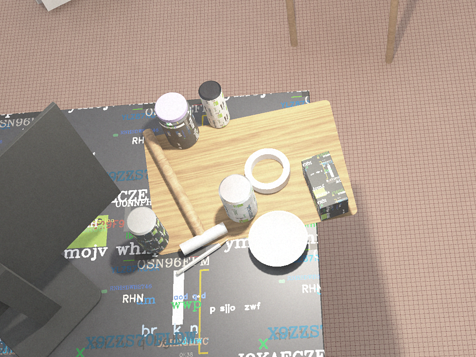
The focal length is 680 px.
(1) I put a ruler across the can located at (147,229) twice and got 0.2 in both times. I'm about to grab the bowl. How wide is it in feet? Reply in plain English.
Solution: Somewhere near 0.4 feet.
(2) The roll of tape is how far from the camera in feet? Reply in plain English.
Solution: Depth: 5.2 feet.
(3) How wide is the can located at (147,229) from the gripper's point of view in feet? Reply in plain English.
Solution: That 0.2 in doesn't fit this picture. I'd estimate 0.2 feet.
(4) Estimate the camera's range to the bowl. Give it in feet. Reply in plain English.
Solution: Around 5 feet.
